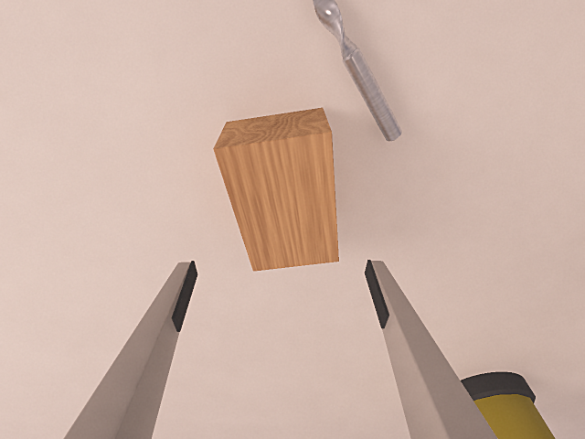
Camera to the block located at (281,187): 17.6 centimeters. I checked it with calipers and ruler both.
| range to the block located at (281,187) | 17.6 centimeters |
